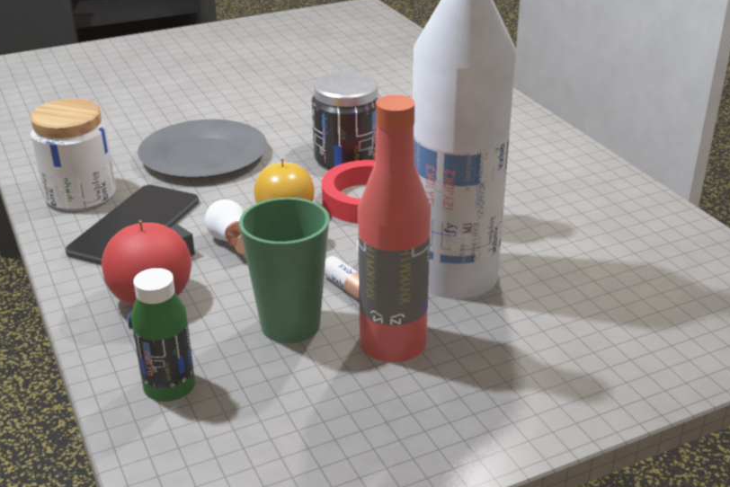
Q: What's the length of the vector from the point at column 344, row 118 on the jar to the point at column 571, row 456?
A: About 19.7 in
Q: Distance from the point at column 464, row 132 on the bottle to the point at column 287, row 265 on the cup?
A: About 7.4 in
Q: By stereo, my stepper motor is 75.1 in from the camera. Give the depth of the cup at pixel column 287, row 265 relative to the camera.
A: About 31.9 in
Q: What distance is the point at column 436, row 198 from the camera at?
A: About 34.3 in
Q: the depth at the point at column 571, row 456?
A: About 29.3 in
